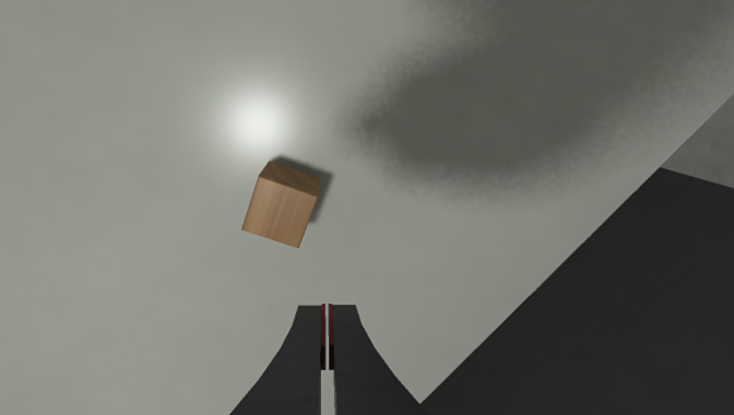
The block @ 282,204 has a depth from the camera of 7 in.
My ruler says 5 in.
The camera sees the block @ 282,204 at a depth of 5 in.
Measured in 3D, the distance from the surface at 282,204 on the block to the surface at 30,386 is 7 in.
